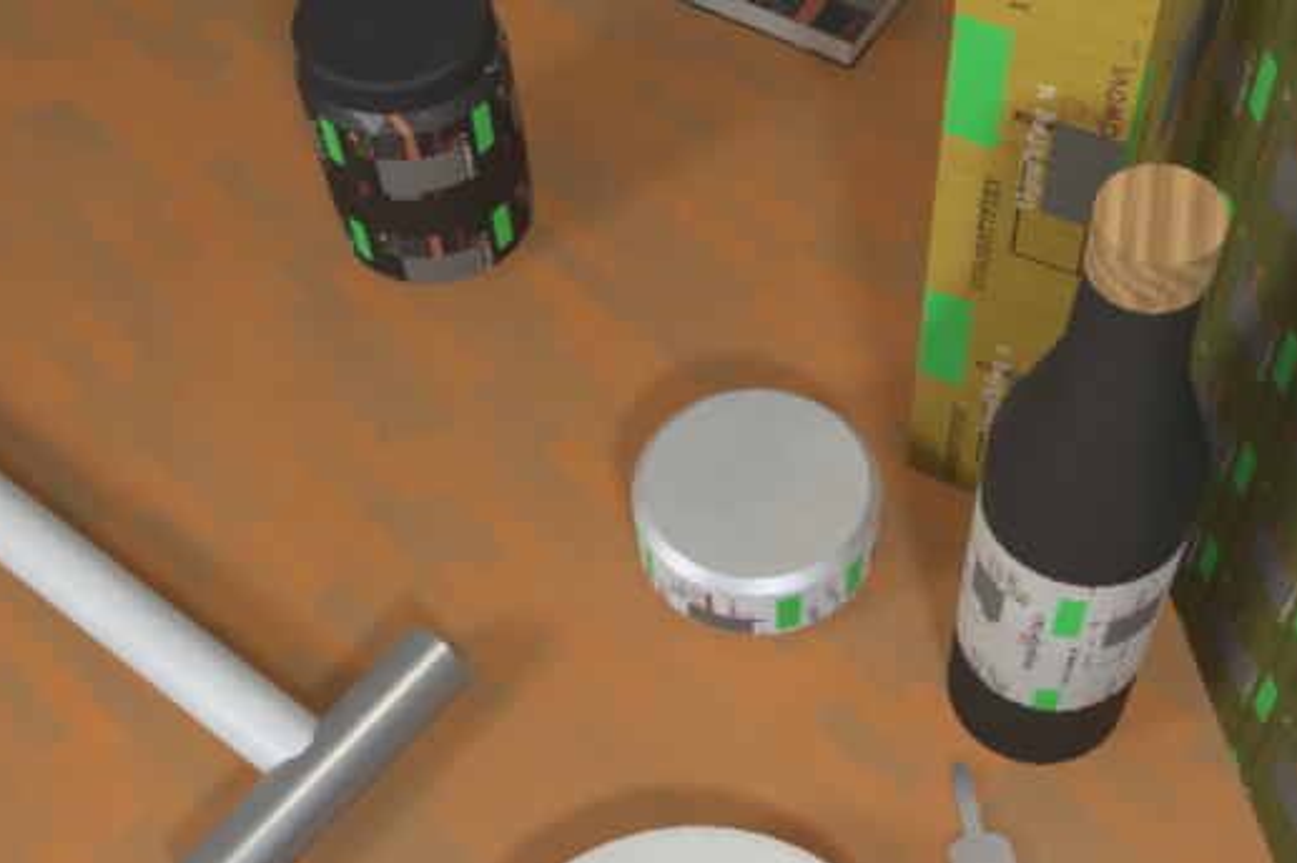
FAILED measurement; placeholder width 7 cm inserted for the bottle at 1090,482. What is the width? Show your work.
Depth ≈ 47.4 cm
Opposite edges: (991, 425), (1199, 501)
Size in pixels = sqrt((1199 - 991)^2 + (501 - 425)^2) = 221 px
Focal length ≈ 1790 px
Physical size = depth * size in pixels / focal length = 47.4 * 221 / 1790 = 5.9 cm
